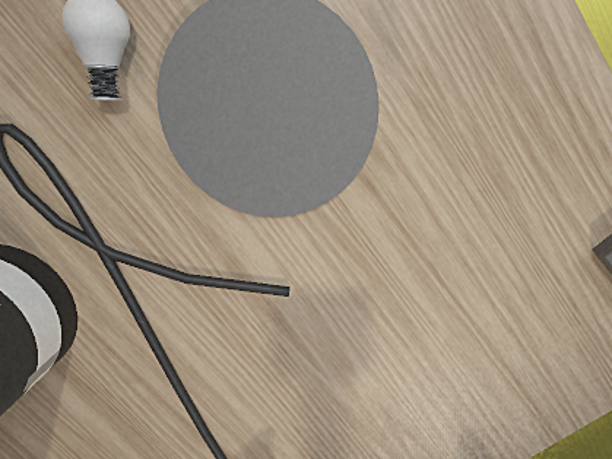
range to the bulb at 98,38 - 196mm
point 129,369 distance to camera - 250mm
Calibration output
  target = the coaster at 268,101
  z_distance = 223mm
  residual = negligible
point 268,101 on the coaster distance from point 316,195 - 43mm
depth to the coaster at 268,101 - 223mm
